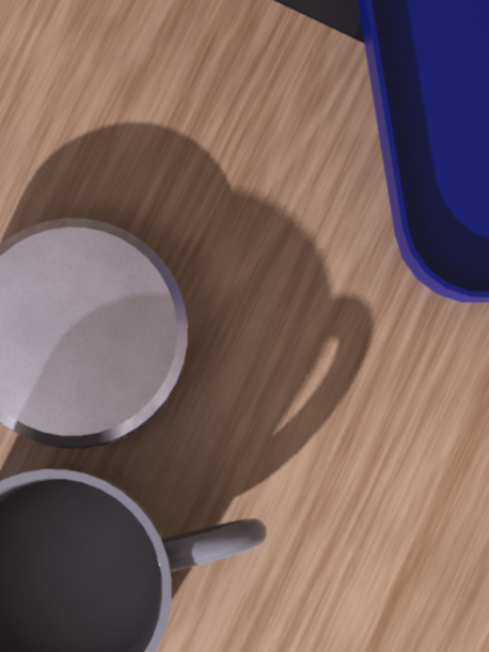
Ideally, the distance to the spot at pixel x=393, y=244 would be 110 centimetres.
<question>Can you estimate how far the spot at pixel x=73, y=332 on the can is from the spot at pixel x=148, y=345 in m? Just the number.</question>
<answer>0.028</answer>
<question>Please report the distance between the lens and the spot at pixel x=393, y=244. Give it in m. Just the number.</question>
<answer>0.671</answer>
